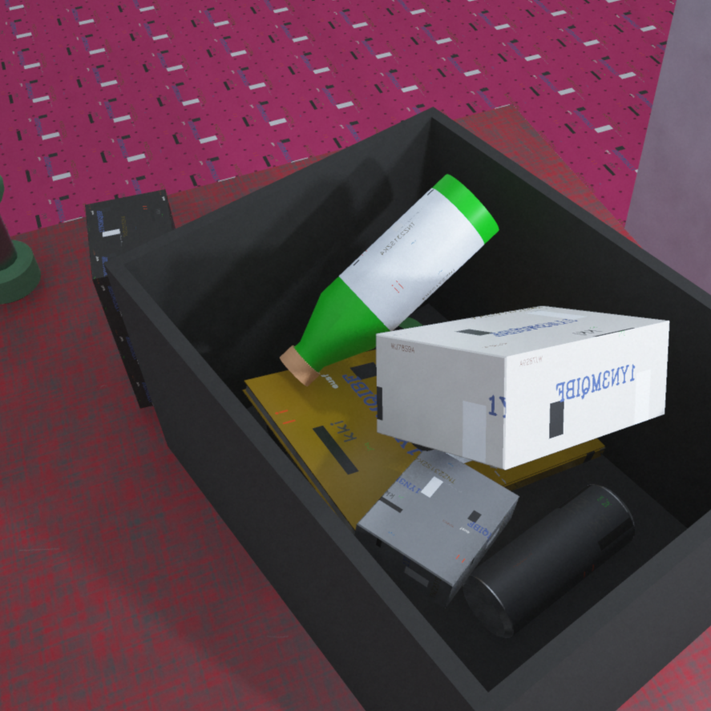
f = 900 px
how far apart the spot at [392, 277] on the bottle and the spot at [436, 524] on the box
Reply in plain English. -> Around 181 mm, point to point.
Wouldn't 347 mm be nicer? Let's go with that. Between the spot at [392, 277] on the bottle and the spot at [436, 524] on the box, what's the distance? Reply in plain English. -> About 181 mm, straight-line.
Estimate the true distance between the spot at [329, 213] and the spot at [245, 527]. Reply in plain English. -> I get 257 mm.
